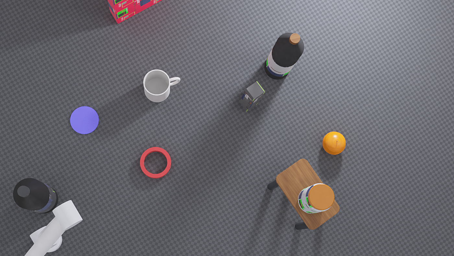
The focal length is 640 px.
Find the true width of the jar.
0.08 m.
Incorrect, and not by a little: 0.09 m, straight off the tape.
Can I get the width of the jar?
0.09 m.
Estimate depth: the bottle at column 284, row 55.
2.29 m.
